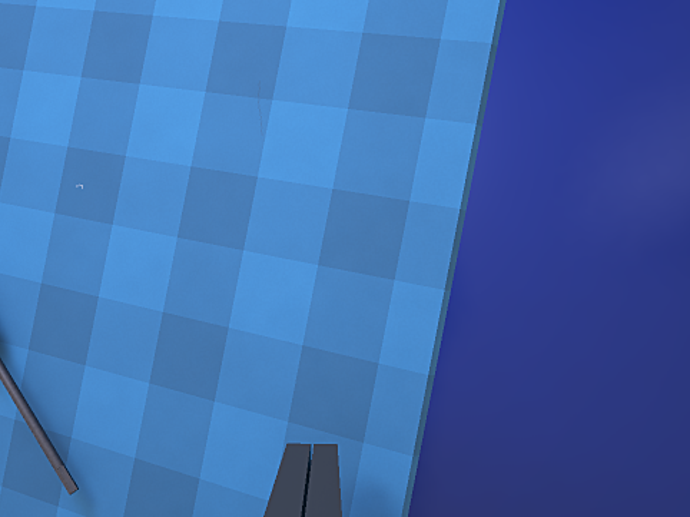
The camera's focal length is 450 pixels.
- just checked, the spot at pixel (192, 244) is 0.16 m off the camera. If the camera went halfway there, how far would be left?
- 0.08 m
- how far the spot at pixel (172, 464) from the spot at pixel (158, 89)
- 0.135 m
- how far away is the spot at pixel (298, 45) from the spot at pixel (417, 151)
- 0.056 m
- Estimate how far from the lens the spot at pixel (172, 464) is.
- 0.158 m
